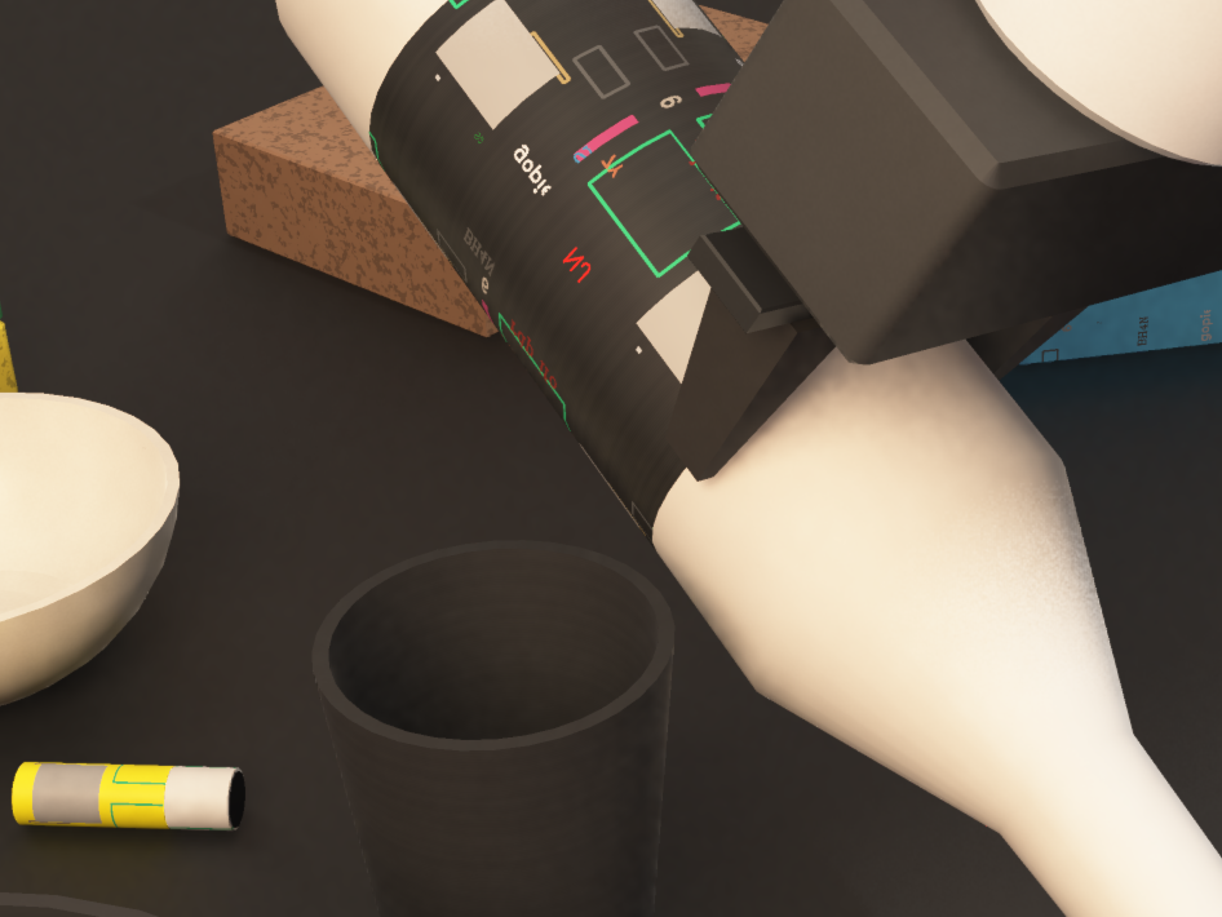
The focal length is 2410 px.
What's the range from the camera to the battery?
Around 543 mm.
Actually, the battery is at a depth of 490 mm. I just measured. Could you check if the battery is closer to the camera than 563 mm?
yep
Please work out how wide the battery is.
13 mm
